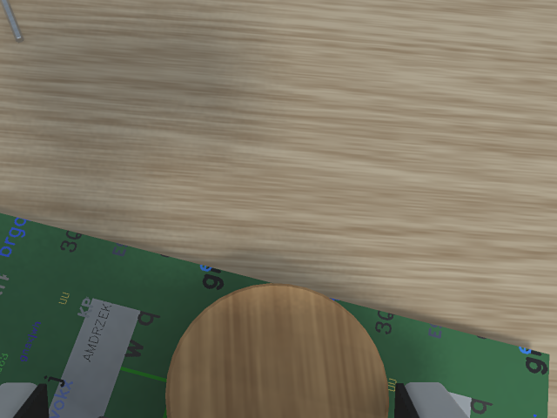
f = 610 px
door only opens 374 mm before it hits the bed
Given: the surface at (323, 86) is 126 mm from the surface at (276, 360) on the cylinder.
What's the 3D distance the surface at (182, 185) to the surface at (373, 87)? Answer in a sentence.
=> It comes to 87 mm.
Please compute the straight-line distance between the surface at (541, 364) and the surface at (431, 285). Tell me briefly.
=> 41 mm
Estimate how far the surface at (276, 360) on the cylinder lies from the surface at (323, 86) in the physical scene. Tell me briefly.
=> 126 mm
